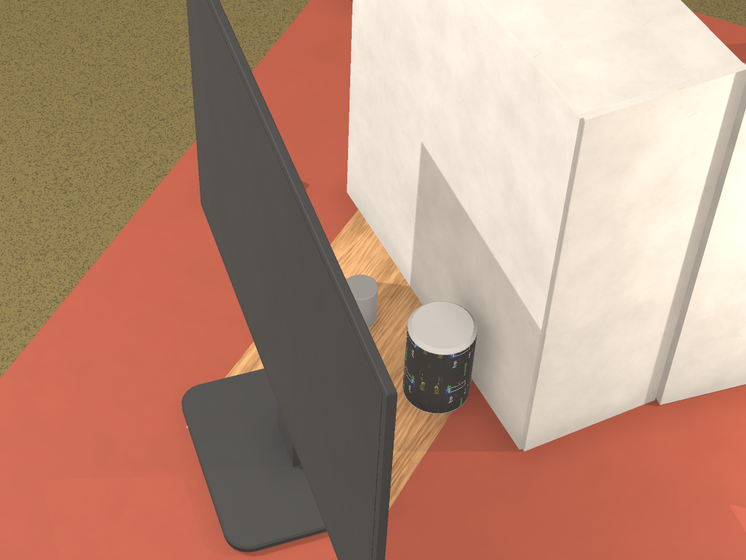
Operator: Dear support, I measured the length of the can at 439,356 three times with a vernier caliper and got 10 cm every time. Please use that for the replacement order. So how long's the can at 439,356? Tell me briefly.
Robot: 10 cm end to end.
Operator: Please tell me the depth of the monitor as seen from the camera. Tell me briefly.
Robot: 109 cm.
